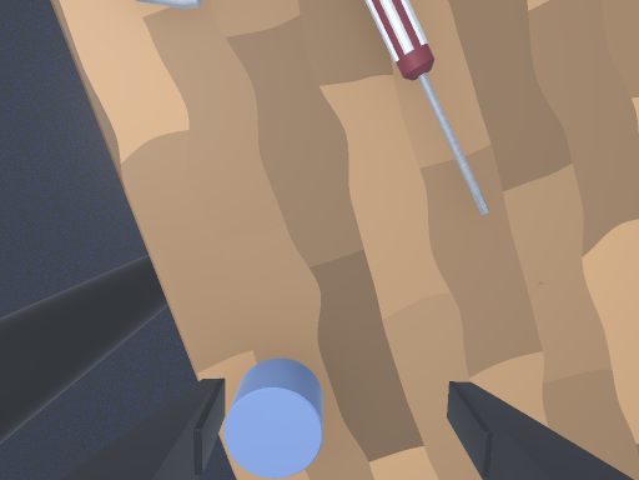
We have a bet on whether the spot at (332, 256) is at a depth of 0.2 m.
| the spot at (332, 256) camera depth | 0.197 m |
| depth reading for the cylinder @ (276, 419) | 0.176 m |
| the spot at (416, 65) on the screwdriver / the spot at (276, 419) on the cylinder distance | 0.165 m |
